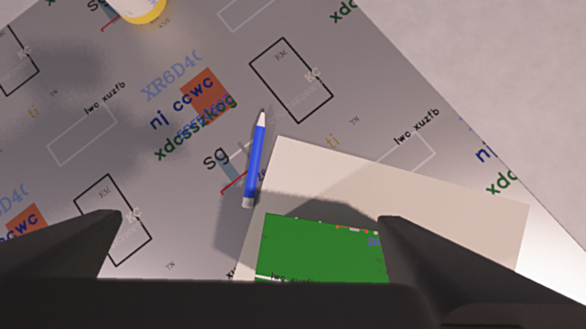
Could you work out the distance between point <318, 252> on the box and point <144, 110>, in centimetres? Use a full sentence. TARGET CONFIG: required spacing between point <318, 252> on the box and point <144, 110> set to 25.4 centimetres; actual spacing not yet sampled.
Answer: Going straight from point <318, 252> on the box to point <144, 110> covers 26.7 centimetres.
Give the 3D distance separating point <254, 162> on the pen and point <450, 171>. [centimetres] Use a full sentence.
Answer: Going straight from point <254, 162> on the pen to point <450, 171> covers 19.9 centimetres.
